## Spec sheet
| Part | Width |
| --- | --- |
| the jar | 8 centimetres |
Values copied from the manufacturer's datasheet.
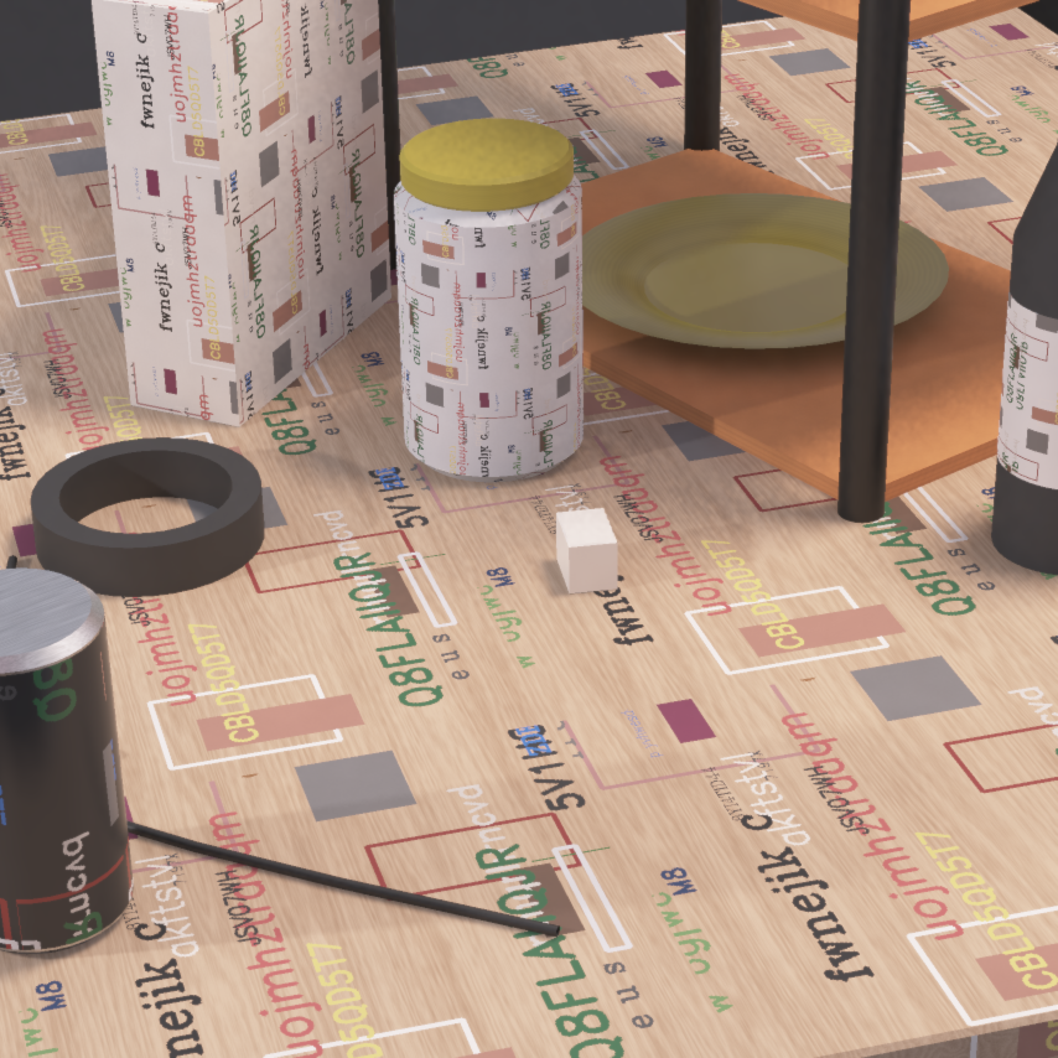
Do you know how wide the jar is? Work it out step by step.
Physical size = 8.0 cm (your figure)
No estimate is needed, so the answer is 8.0 cm.
